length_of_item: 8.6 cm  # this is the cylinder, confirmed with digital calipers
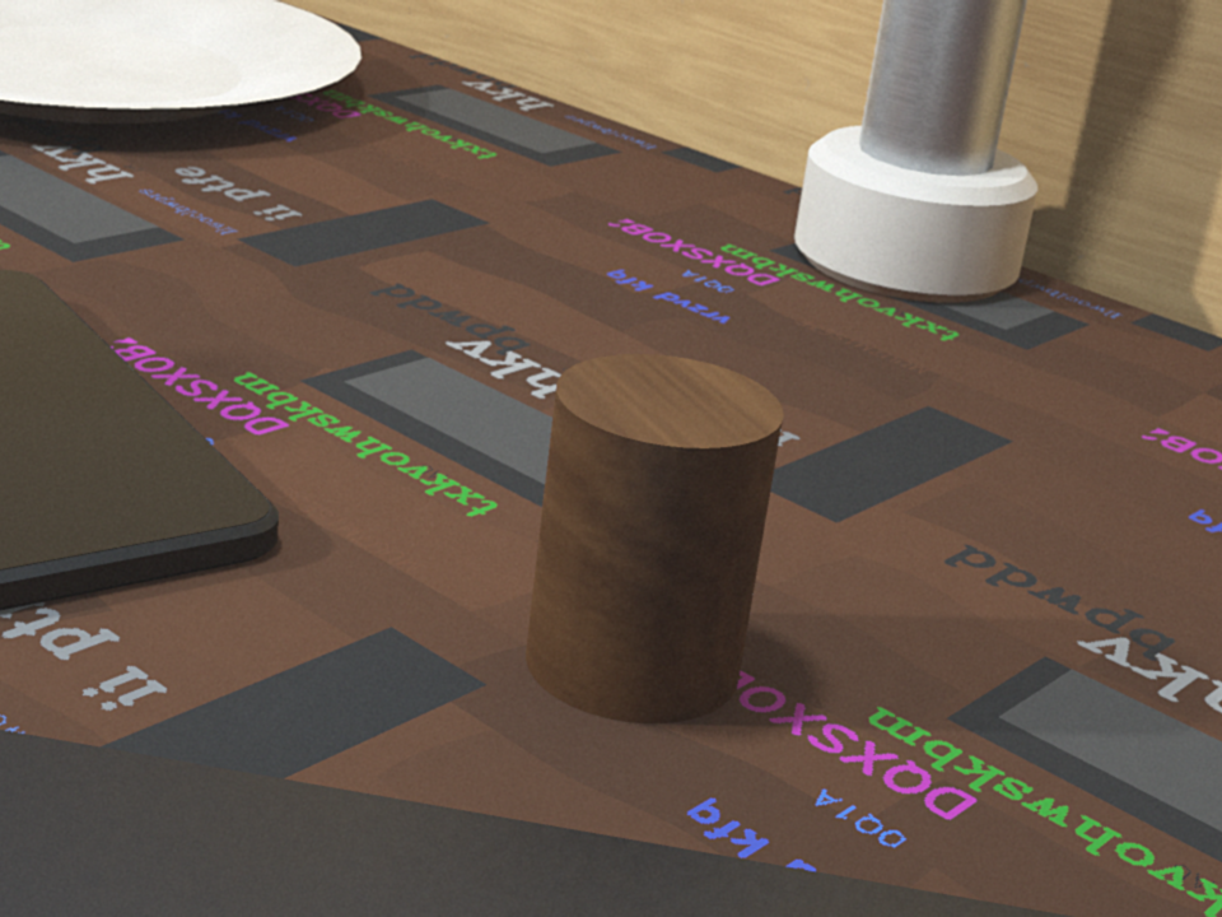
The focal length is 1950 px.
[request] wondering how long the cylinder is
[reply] 8.6 cm
